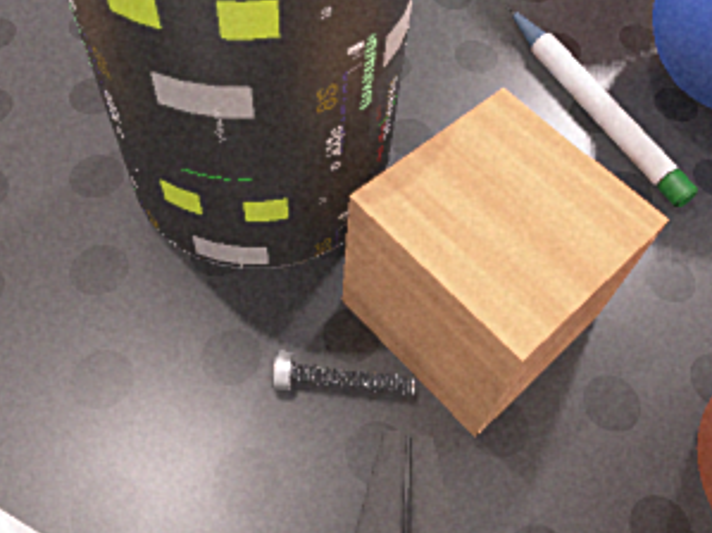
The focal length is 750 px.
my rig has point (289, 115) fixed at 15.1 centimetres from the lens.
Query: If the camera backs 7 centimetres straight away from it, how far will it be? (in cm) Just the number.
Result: 22.1
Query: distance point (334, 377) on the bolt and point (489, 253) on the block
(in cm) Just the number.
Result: 5.5
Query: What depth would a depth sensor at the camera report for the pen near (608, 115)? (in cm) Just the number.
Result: 23.4
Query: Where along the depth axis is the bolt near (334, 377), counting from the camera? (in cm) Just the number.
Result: 18.8
